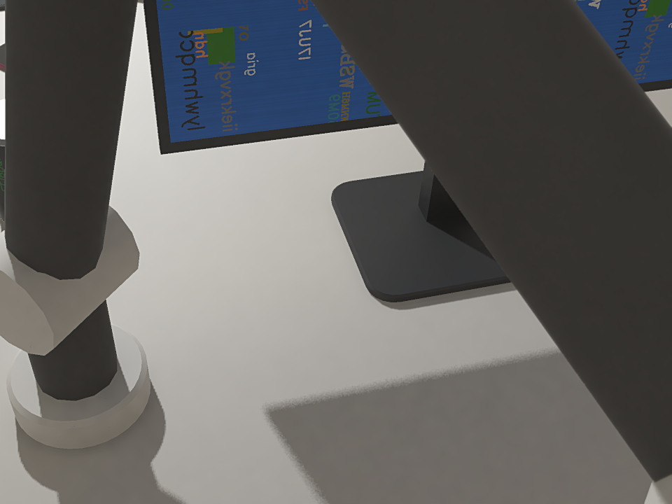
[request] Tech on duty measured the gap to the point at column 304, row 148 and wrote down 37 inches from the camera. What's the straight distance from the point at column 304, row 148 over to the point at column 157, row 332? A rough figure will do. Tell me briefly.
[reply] I get 11 inches.
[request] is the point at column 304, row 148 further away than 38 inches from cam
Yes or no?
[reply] No.
